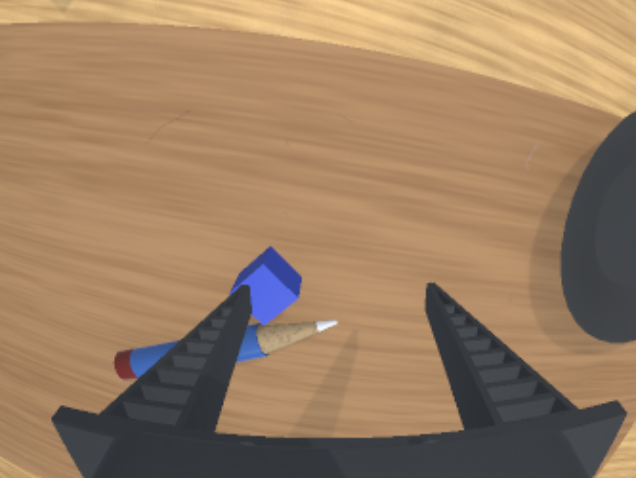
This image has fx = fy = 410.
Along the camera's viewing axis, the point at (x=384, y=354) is 22.7 cm out.
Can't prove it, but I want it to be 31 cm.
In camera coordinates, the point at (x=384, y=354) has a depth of 22.7 cm.
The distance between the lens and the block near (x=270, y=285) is 18.8 cm.
